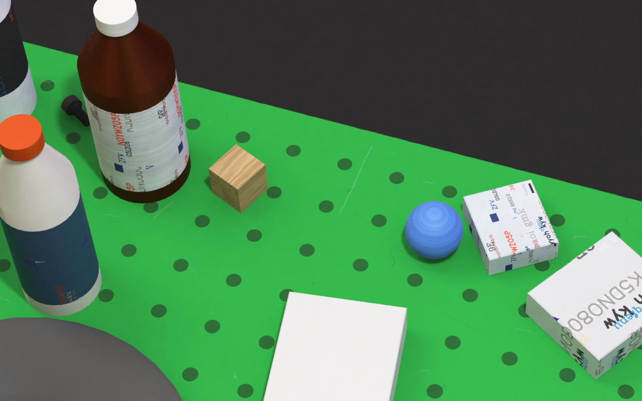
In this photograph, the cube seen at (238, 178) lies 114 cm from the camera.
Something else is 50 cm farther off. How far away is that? 164 cm
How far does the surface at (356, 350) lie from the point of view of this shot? 106 cm
